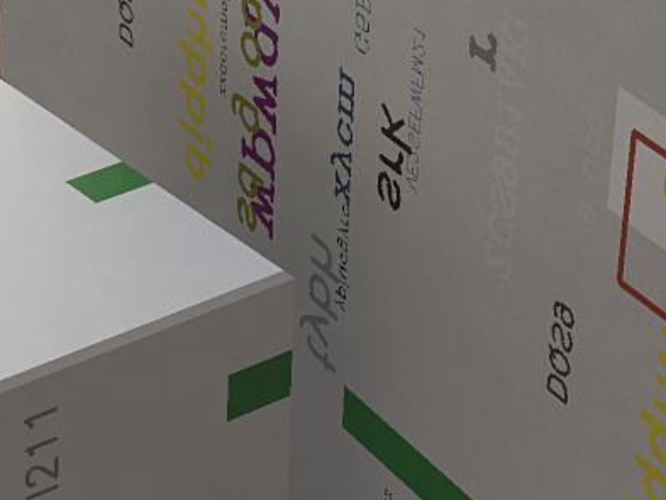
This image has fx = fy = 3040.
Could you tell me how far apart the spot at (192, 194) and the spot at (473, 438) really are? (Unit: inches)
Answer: 2.2 inches
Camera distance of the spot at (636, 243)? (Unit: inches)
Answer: 10.7 inches
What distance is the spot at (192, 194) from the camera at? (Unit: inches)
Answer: 13.6 inches
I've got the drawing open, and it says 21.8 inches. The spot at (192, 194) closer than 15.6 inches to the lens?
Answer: no
